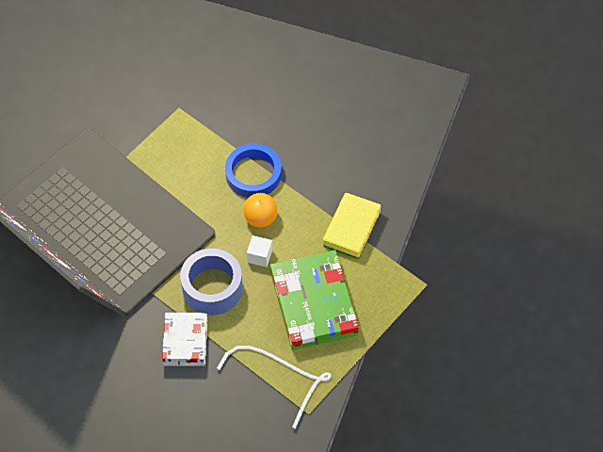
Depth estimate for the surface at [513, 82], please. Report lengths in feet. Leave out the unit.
12.5
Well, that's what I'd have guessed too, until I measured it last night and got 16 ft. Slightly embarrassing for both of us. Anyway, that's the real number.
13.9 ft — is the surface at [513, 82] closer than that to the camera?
No
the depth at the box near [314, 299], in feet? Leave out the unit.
11
